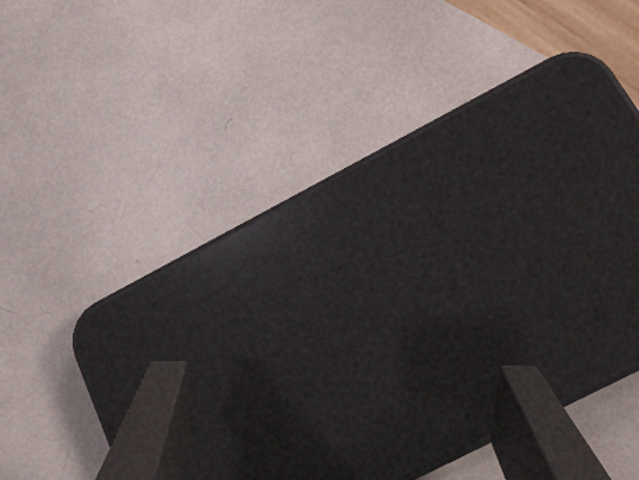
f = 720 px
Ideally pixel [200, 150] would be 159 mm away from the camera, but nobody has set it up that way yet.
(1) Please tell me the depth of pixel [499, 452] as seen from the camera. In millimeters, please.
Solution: Measured from the camera, pixel [499, 452] is 148 mm away.
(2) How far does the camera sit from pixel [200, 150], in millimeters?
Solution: The distance between the lens and pixel [200, 150] is 193 mm.
